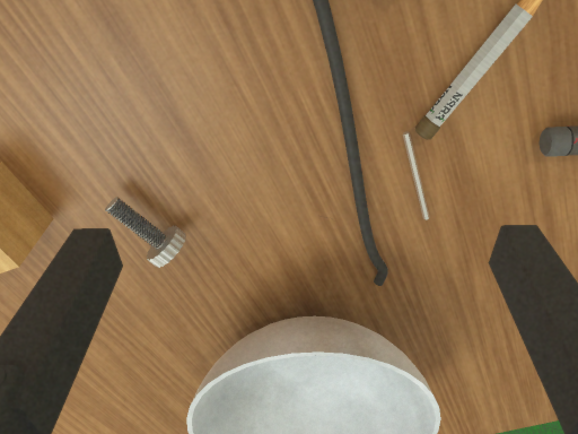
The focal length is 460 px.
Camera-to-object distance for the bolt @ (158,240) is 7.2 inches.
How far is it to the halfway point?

3.6 inches.

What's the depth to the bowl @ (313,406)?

10.1 inches.

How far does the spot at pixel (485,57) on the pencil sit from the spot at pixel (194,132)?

4 inches.

